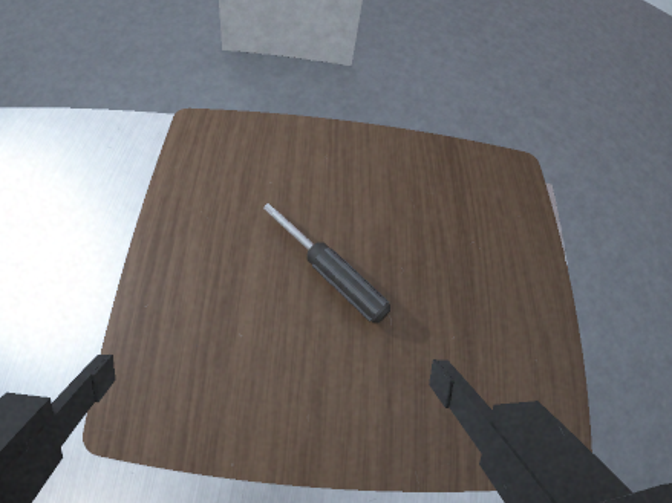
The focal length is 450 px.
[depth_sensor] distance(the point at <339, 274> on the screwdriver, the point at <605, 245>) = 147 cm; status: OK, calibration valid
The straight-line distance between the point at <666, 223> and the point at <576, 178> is 49 cm.
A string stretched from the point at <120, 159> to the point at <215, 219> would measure 11 cm.
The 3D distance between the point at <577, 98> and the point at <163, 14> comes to 198 cm.
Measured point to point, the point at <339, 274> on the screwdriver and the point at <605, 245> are 147 cm apart.
